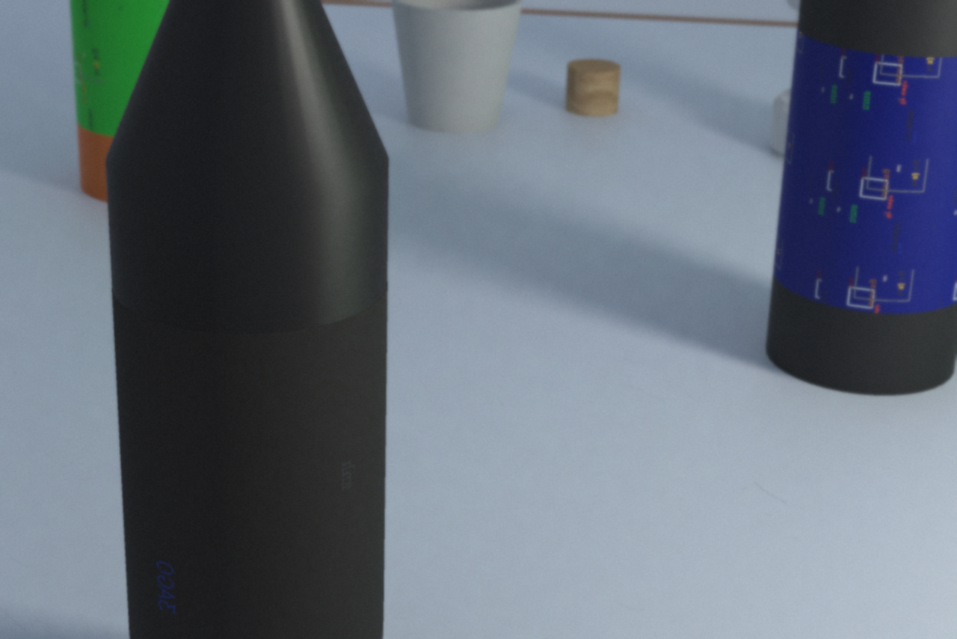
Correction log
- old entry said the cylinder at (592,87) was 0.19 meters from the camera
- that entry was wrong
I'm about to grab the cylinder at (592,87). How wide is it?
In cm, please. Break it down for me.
Distance ≈ 121.3 cm
Edge pixels: (566, 86), (618, 89)
Apparent size = √((618 - 566)² + (89 - 86)²) = 52 px
Focal length ≈ 1790 px
Real size = distance × apparent size / focal length = 121.3 × 52 / 1790 = 3.5 cm
